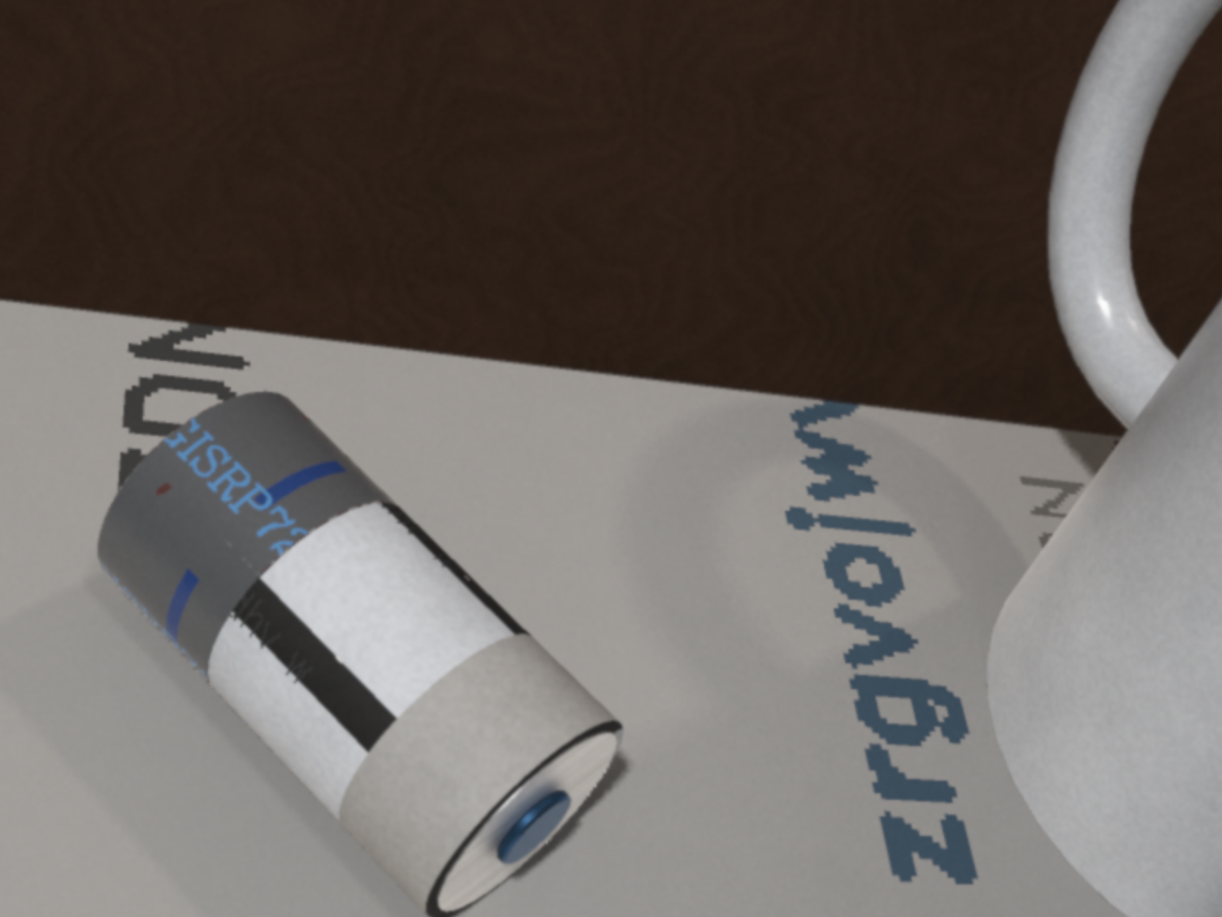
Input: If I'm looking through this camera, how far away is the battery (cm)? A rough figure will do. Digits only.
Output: 17
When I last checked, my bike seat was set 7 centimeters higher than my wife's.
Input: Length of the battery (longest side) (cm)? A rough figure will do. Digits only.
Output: 5
